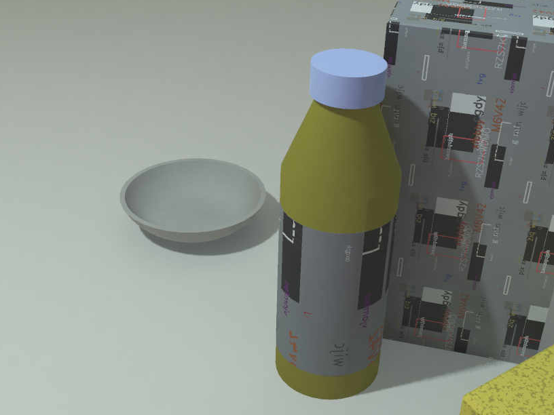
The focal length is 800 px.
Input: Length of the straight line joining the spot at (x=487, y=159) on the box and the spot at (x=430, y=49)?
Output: approximately 0.055 m
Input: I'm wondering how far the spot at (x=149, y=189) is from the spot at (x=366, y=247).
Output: approximately 0.216 m
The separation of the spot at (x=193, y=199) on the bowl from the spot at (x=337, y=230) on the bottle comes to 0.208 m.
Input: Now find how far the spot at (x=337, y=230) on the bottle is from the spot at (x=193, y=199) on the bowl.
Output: 0.208 m
